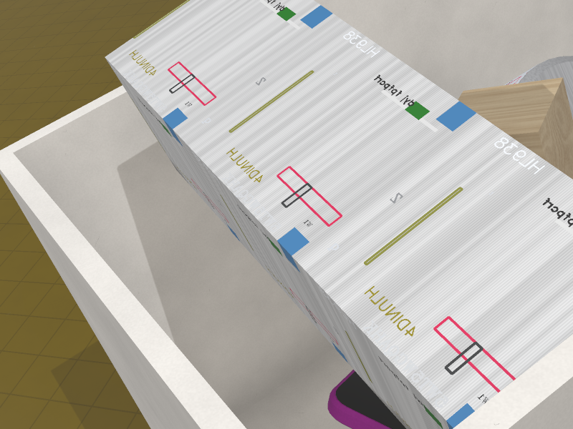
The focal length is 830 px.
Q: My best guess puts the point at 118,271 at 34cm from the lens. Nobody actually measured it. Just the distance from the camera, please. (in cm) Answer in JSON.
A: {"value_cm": 41}
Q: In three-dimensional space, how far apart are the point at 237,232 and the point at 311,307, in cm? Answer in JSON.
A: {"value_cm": 6.1}
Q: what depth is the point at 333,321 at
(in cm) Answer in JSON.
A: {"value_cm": 25.5}
